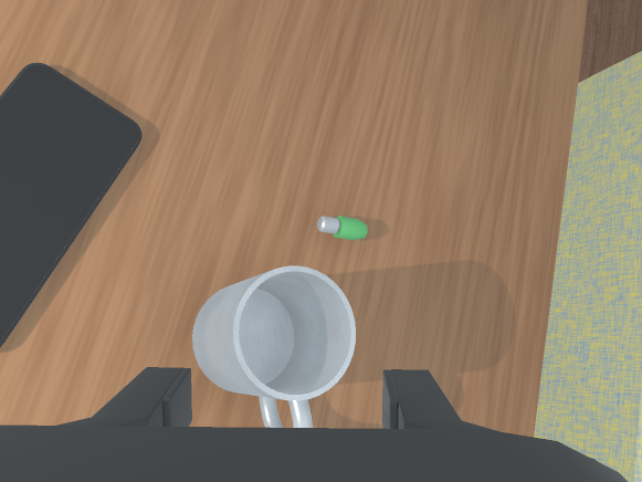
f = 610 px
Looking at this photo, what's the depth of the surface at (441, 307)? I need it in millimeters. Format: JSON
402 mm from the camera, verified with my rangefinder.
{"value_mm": 402}
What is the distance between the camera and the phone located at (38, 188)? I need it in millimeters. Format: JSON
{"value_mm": 301}
